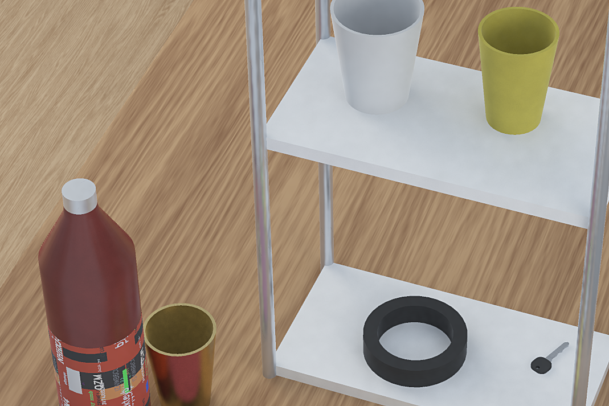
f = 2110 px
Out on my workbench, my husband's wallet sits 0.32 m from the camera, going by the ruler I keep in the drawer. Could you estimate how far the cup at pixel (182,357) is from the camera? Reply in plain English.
2 m or so.

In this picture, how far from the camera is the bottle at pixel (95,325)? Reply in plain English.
Estimated at 1.91 m.

